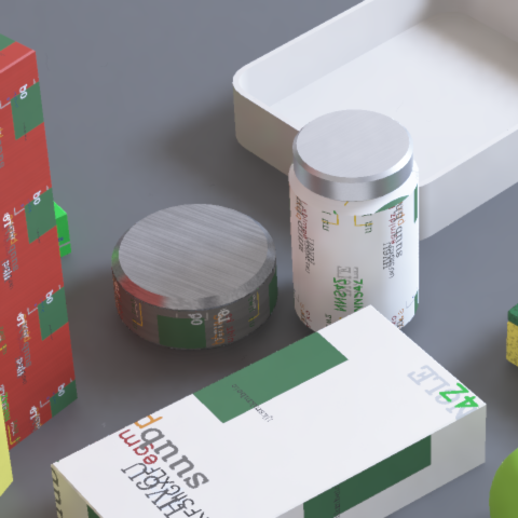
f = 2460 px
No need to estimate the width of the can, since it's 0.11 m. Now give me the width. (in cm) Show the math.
Actual size = 11.0 cm (given)
No estimate is needed, so the answer is 11.0 cm.
